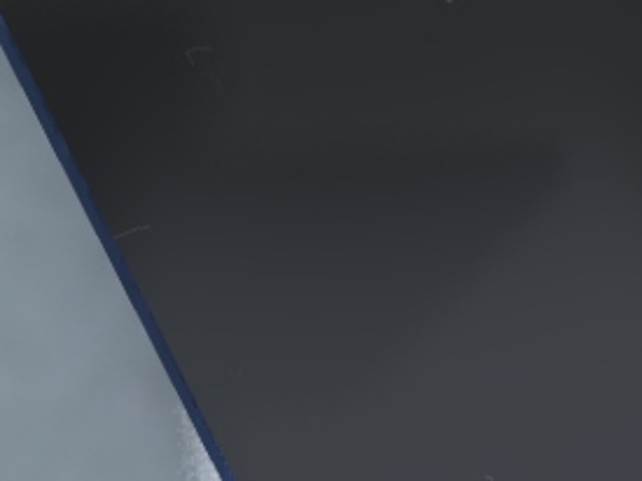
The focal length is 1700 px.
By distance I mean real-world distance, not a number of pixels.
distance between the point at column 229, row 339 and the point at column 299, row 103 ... 0.028 meters
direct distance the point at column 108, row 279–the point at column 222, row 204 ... 0.02 meters
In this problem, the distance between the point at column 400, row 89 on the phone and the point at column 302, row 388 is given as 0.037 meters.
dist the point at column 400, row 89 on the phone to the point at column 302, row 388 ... 0.037 meters
